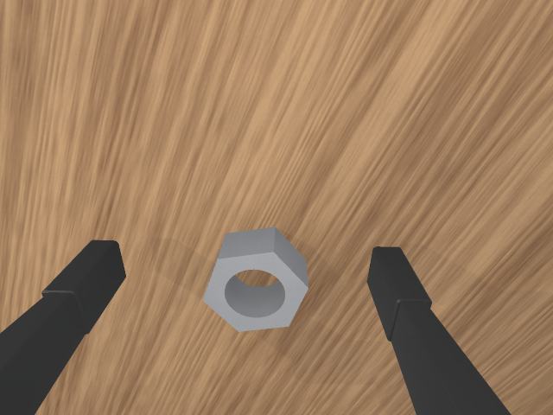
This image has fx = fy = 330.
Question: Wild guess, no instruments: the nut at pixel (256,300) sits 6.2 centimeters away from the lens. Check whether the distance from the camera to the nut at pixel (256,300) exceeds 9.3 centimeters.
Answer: Yep.

